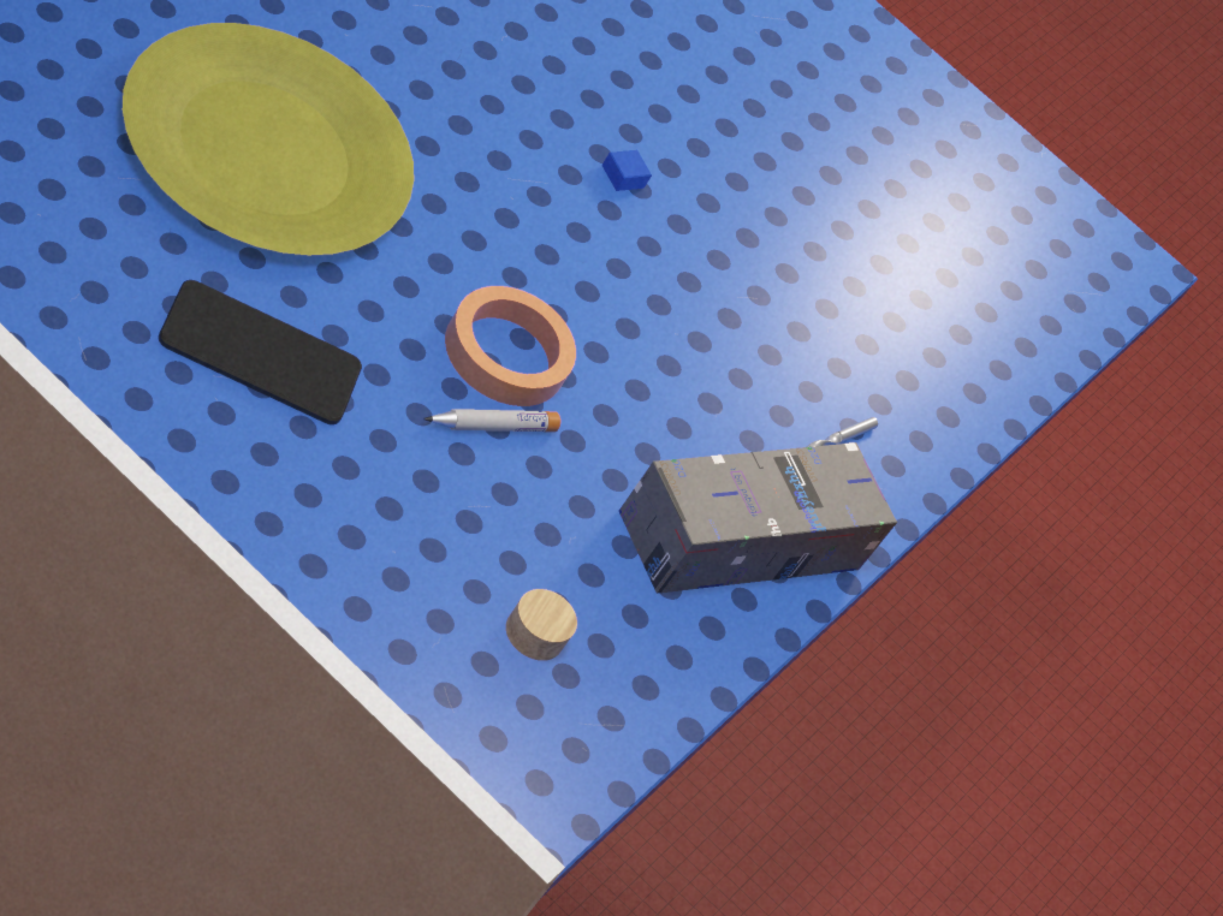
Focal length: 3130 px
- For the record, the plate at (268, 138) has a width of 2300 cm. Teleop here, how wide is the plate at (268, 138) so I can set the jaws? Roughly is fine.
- Roughly 25 cm. The 2300 cm figure must have the wrong number or unit.
